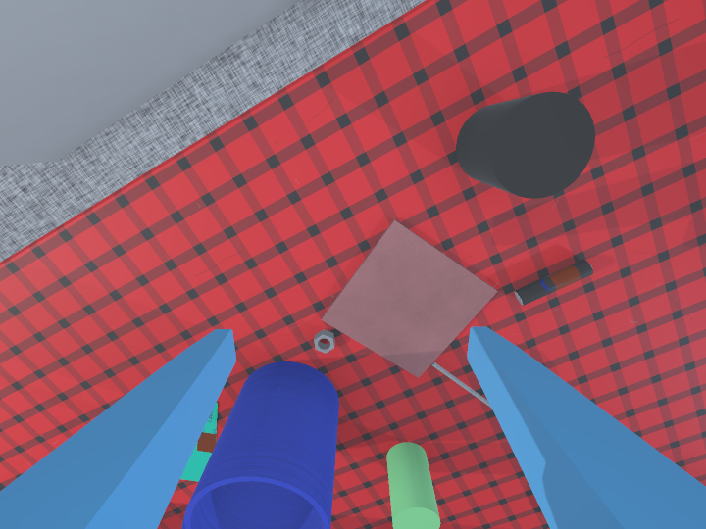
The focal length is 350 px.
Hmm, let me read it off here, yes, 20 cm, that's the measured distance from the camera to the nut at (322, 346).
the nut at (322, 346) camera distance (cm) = 20
